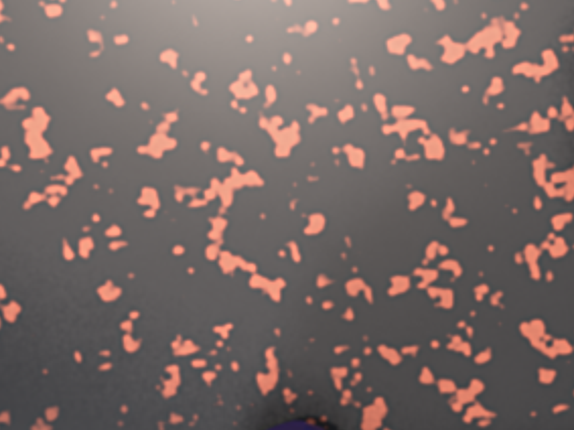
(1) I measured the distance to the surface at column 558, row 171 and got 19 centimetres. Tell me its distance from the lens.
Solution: 19 centimetres
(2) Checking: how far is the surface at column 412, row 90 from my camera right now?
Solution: 19 centimetres
